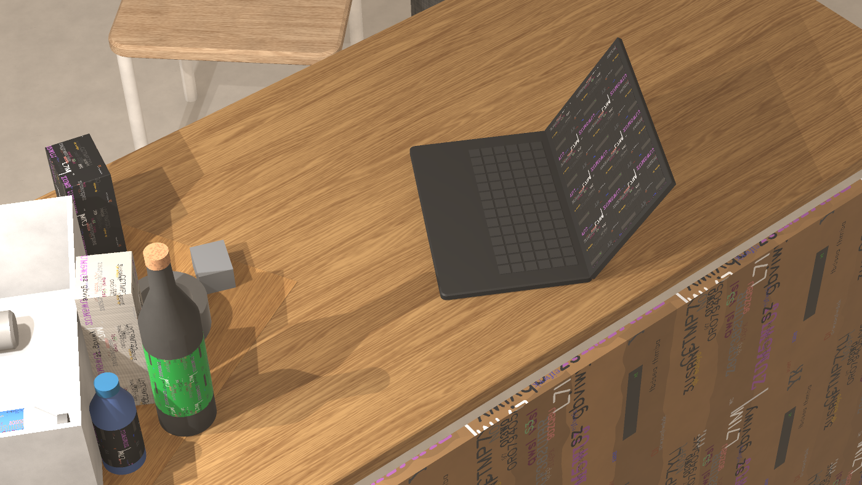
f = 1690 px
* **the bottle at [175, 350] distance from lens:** 2.06 m
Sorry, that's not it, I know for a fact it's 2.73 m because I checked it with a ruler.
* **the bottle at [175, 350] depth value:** 2.73 m
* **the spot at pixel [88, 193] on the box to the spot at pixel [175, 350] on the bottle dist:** 0.47 m
